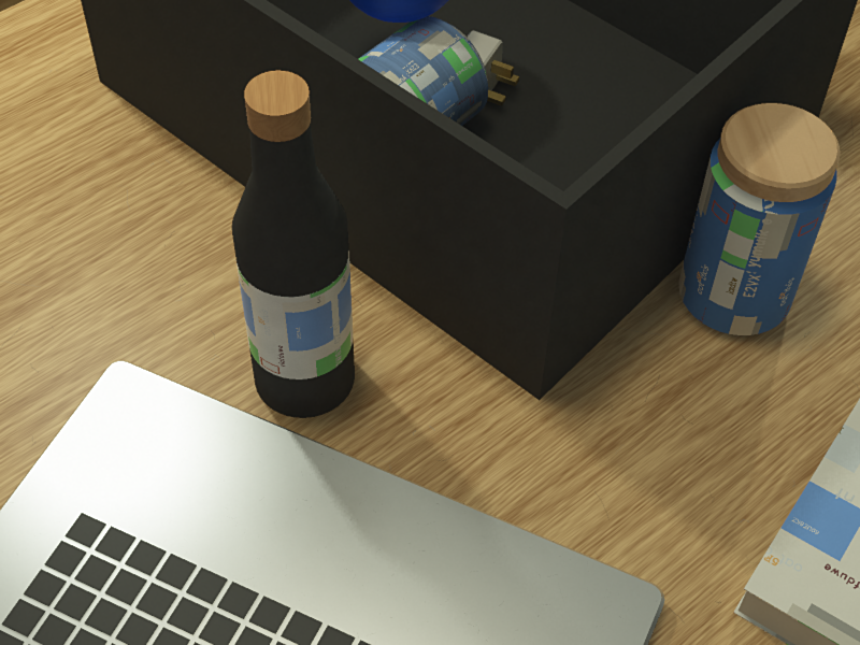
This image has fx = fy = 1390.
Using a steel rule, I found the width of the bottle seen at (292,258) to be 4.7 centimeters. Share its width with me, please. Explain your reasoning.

True span ≈ 4.7 cm (your figure)
No estimate is needed, so the answer is 4.7 cm.
